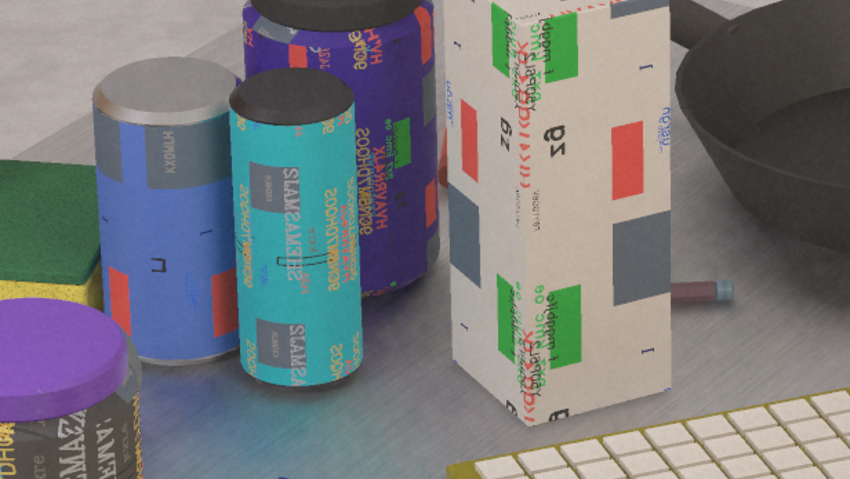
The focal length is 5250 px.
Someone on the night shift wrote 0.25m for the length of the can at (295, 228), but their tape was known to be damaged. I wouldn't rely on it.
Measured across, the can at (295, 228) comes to 0.05m.
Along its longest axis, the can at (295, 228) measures 0.14m.
